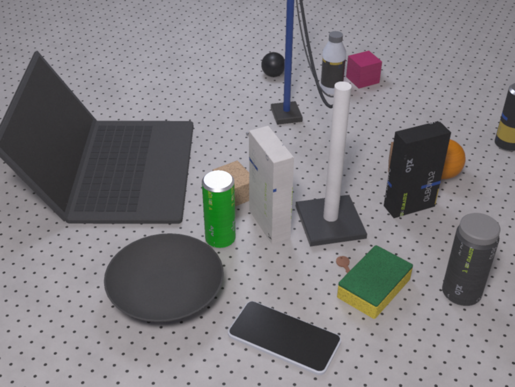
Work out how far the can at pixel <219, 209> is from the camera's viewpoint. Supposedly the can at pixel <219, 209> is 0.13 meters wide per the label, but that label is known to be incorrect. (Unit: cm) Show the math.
Real size ≈ 5.1 cm
Endpoints: (203, 210), (234, 208)
Apparent size = sqrt((234 - 203)^2 + (210 - 208)^2) = 31 px
Focal length ≈ 720 px
Depth = focal length * real size / apparent size = 720 * 5.1 / 31 = 118.5 cm
